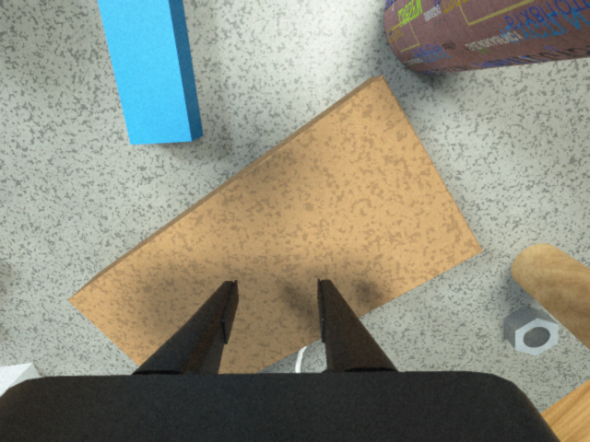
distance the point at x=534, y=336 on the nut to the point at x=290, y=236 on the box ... 7.1 in
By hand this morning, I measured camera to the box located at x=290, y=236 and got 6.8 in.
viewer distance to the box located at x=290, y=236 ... 6.8 in
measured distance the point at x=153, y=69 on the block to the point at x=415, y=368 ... 9.6 in
